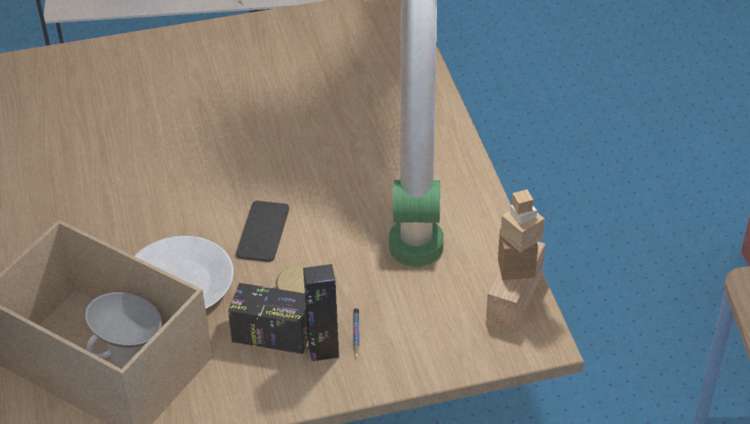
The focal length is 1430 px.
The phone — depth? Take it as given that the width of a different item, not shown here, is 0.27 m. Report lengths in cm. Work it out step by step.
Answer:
Physical span ~ 7.0 cm
Edges: (245, 225), (280, 236)
Span in pixels = sqrt((280 - 245)**2 + (236 - 225)**2) = 37 px
Depth = focal length * physical span / span in pixels = 1430 * 7.0 / 37 = 270.5 cm
